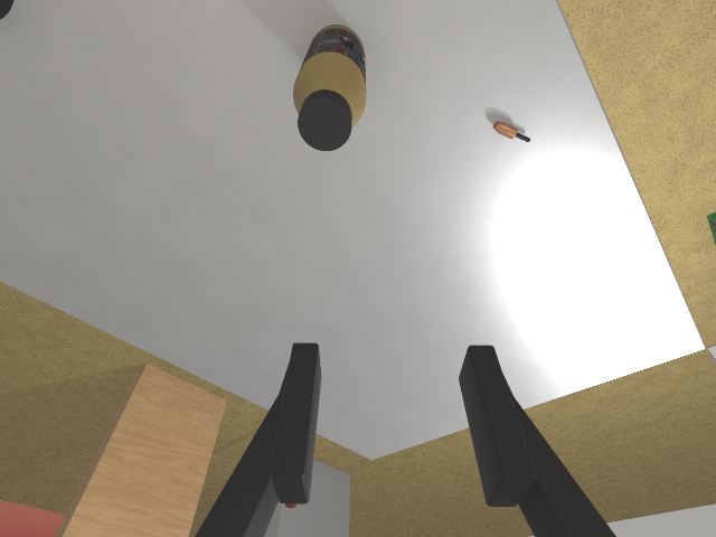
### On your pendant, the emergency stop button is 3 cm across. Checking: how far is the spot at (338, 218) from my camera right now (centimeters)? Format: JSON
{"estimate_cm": 42.9}

